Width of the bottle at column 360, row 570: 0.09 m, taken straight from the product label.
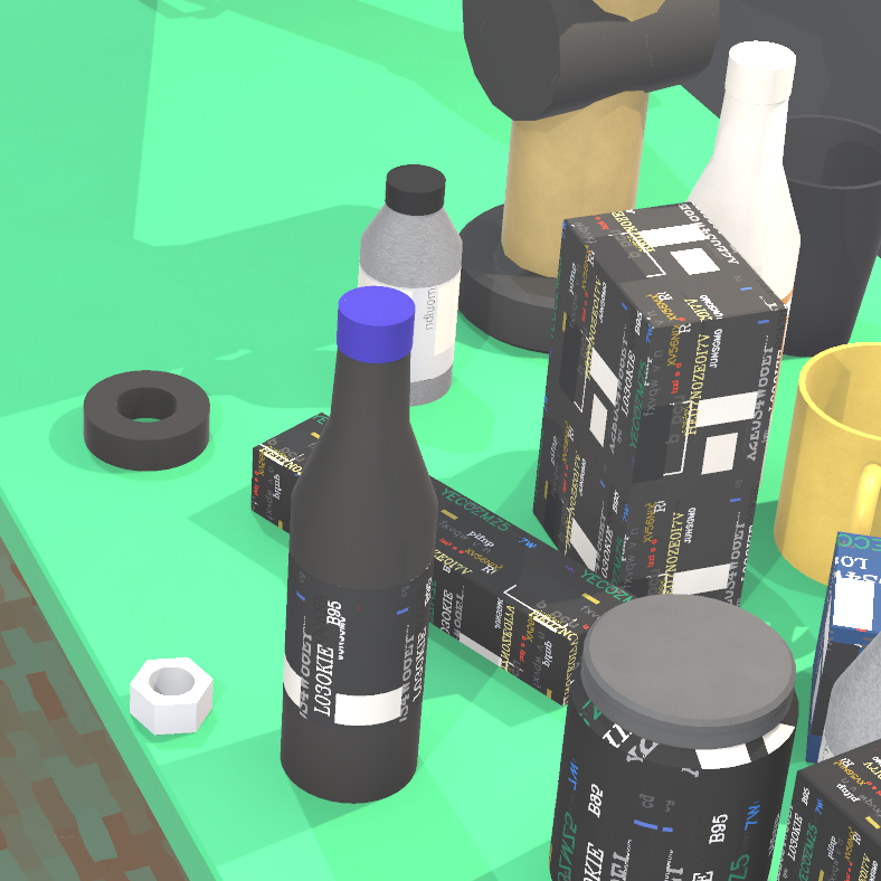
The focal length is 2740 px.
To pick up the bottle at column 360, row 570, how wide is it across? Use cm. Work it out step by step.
Real size = 9.0 cm, as given
No estimate is needed, so the answer is 9.0 cm.
